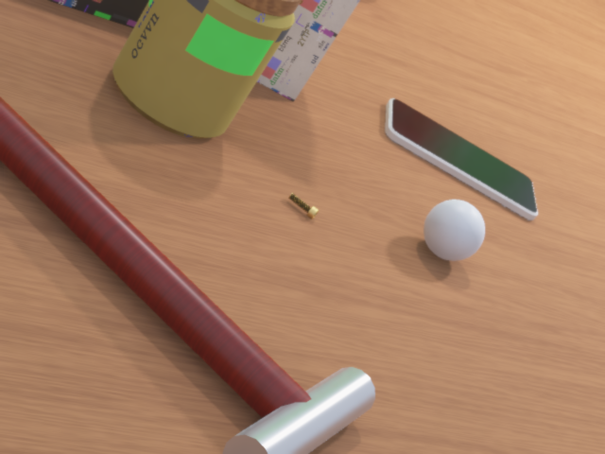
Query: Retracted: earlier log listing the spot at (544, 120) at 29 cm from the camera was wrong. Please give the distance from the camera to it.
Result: around 127.2 cm
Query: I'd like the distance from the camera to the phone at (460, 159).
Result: around 105 cm
